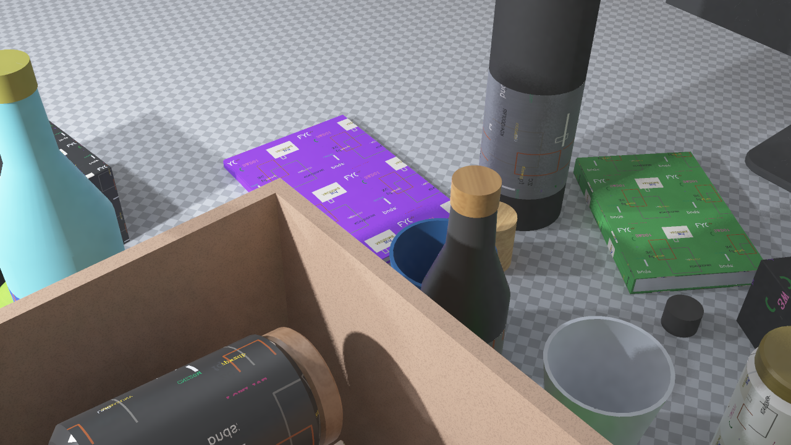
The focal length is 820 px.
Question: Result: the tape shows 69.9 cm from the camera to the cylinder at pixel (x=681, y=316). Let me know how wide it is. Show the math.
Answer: Distance = 69.9 cm (from the question)
Edges: (663, 310), (699, 321)
Size in pixels = √((699 - 663)² + (321 - 310)²) = 38 px
Real size = distance × size in pixels / focal length = 69.9 × 38 / 820 = 3.2 cm
